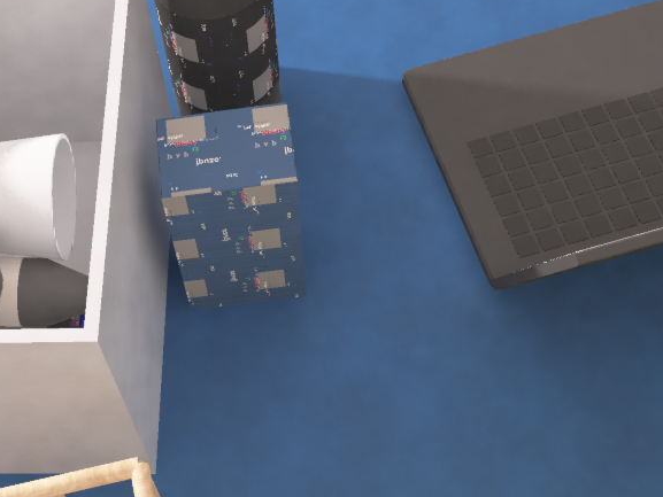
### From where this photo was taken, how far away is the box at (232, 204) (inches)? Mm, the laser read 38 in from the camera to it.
38 in from the camera.

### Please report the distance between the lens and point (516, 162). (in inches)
The camera is 46.1 in from point (516, 162).

